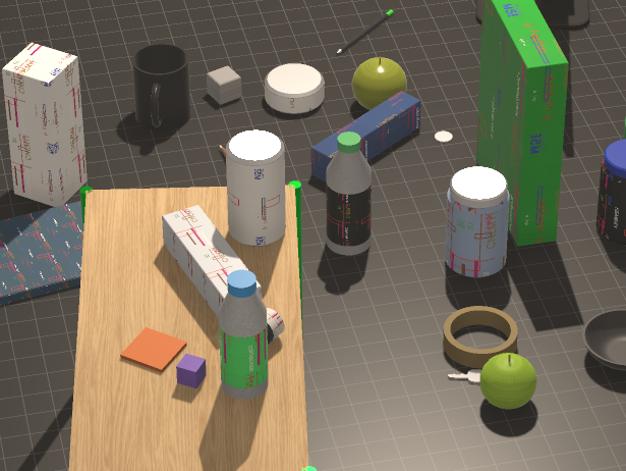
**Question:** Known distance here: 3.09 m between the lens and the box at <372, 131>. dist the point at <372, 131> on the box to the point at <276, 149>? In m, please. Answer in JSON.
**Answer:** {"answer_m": 0.59}

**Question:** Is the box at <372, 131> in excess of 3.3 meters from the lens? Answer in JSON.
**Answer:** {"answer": false}

